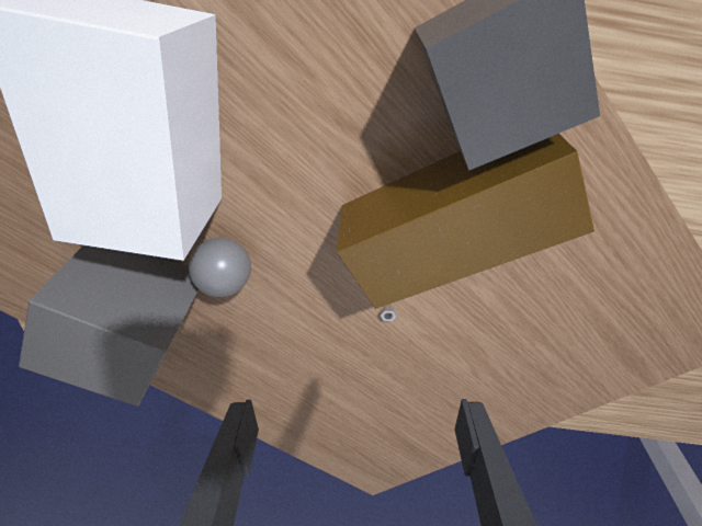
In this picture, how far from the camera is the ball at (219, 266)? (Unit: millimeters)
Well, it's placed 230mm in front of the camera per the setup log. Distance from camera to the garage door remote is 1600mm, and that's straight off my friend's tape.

230mm

